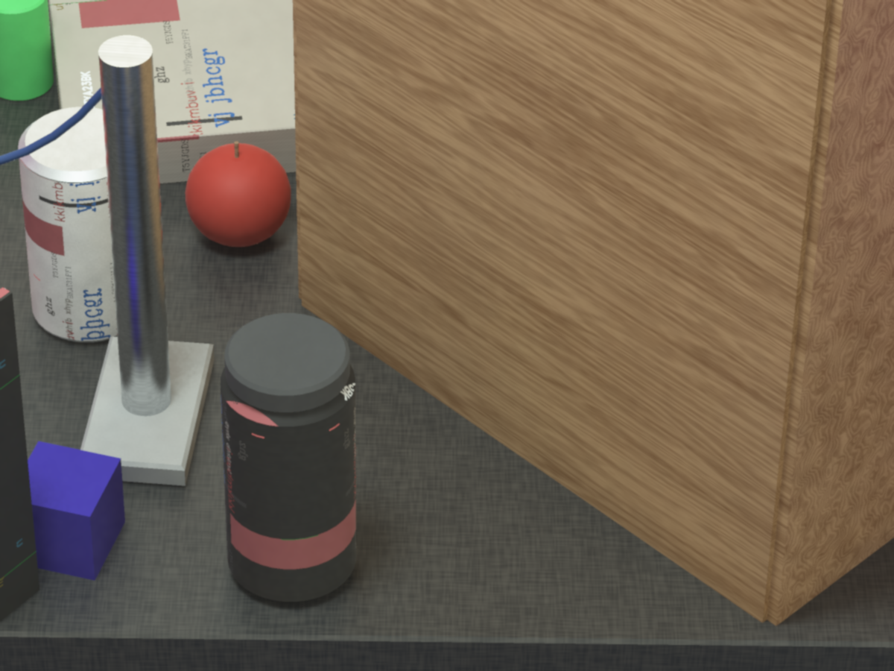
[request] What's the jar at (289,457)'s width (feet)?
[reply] The physical width of the jar at (289,457) comes out to 0.2 feet.
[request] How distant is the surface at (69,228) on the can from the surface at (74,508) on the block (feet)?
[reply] From the surface at (74,508) on the block to the surface at (69,228) on the can it is 0.6 feet.
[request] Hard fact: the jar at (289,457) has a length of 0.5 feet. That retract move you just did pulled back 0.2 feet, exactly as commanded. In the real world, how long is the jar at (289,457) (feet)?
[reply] The longest visible dimension of the jar at (289,457) is 0.5 feet.
